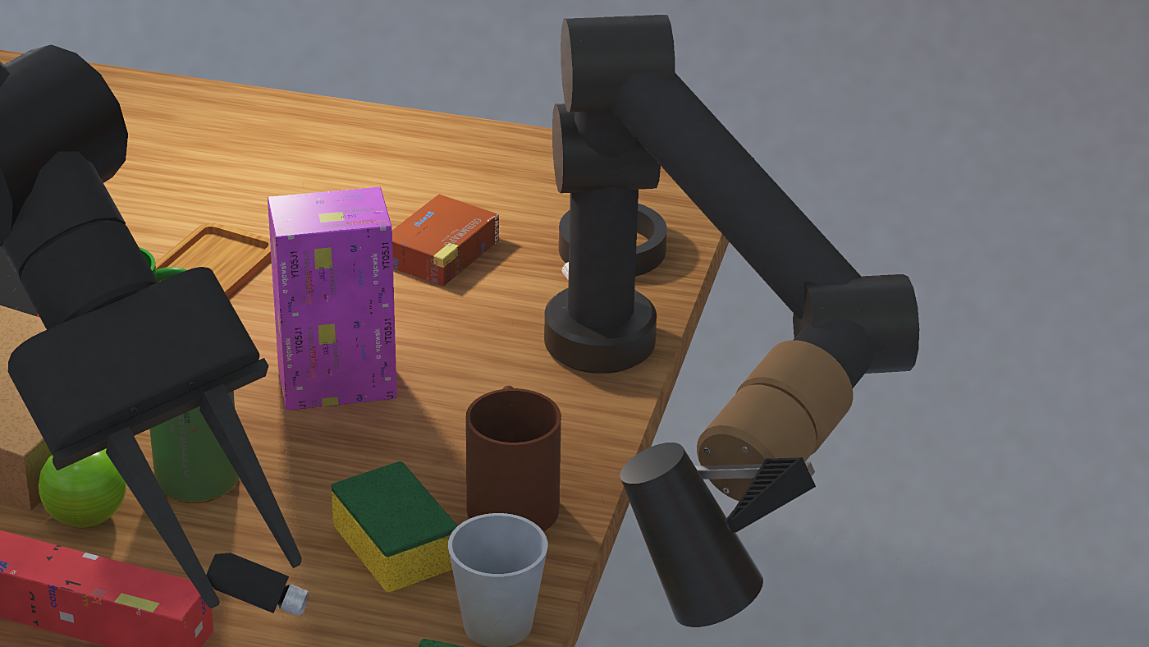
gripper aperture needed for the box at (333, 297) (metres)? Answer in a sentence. I'd estimate 0.09 m.
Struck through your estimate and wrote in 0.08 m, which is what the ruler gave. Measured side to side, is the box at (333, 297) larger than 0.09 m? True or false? false
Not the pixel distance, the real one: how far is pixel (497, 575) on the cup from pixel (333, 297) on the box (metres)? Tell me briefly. Straight line: 0.28 m.
